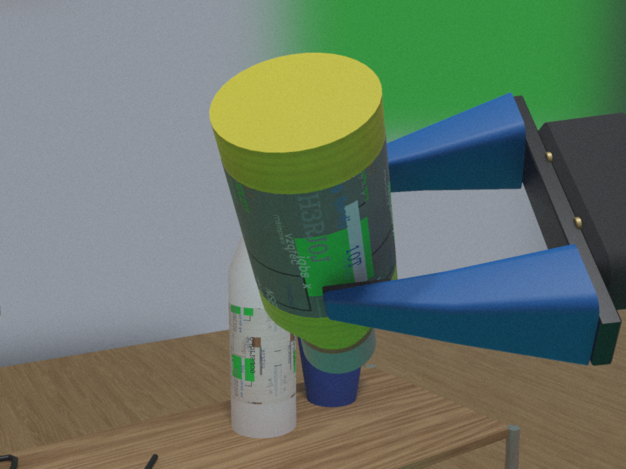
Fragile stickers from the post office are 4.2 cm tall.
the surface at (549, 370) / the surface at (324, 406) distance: 317.4 cm
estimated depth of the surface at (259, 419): 80.9 cm
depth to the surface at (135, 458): 76.5 cm
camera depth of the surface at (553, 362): 391.1 cm
